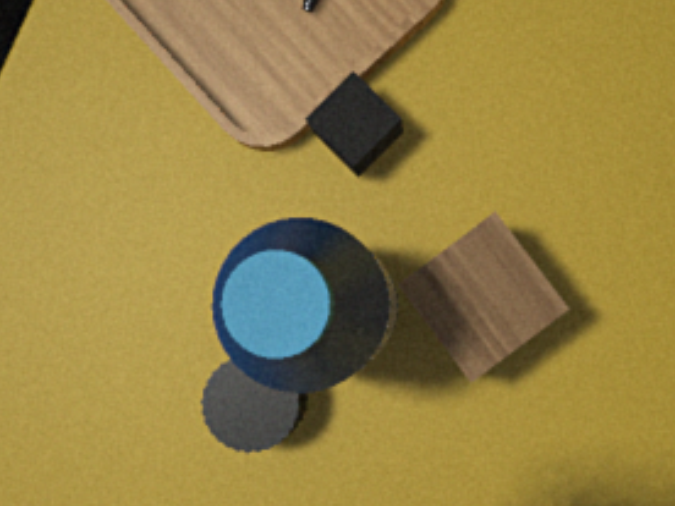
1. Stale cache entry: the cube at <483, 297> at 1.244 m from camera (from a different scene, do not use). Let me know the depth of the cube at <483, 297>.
0.336 m.
